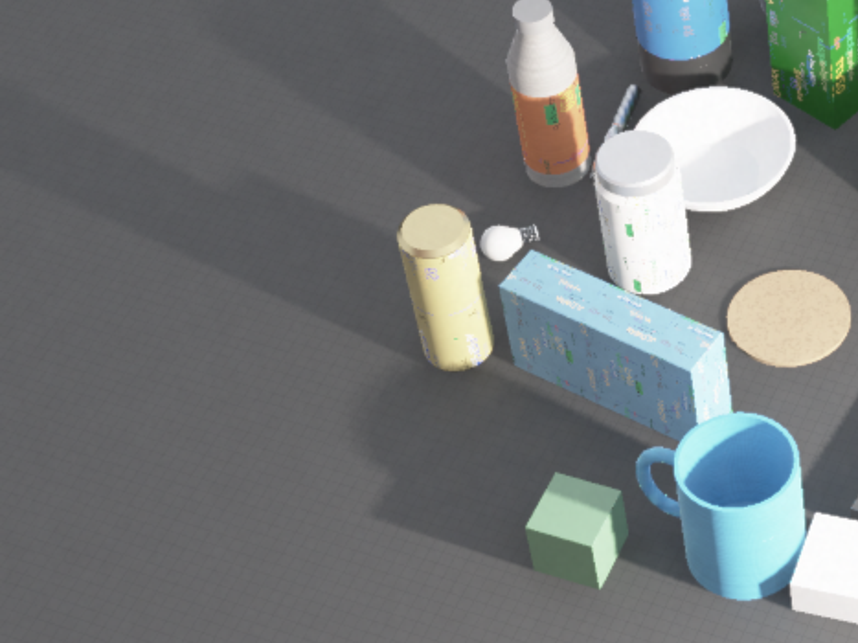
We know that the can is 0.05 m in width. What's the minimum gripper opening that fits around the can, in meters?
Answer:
0.05 m
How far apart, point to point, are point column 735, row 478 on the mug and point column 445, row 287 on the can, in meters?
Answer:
Approx. 0.25 m
